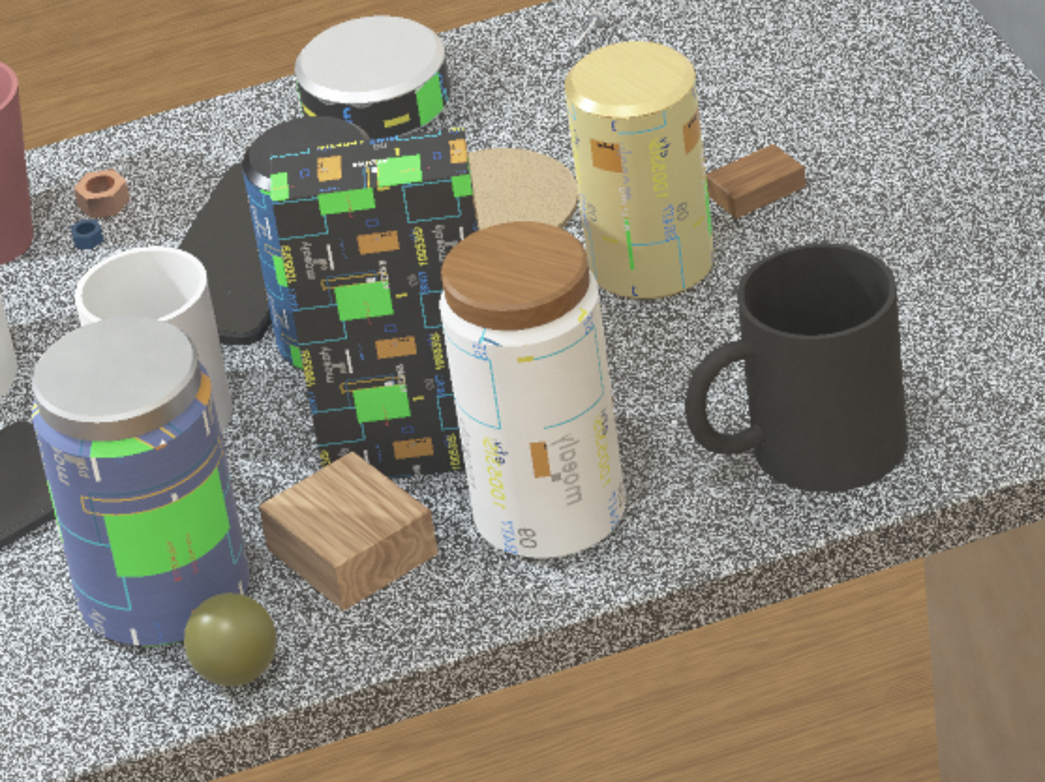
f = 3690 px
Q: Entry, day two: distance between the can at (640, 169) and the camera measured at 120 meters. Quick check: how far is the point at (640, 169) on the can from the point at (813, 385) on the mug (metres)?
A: ~0.18 meters
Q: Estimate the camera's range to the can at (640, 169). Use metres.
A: I think there's been a mix-up: it looks like 1.85 meters, not 120 meters.
